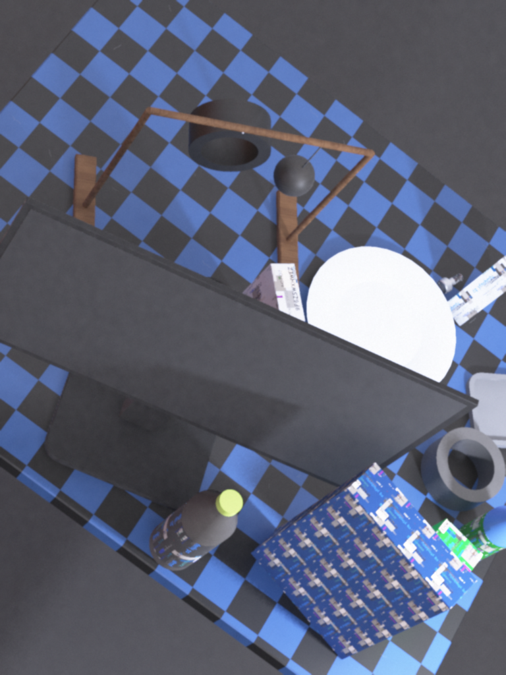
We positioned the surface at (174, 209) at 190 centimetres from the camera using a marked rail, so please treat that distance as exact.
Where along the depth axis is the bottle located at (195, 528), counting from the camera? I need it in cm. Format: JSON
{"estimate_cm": 163}
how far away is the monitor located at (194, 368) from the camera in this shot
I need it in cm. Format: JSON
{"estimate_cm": 161}
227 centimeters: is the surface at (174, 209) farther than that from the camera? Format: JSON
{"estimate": false}
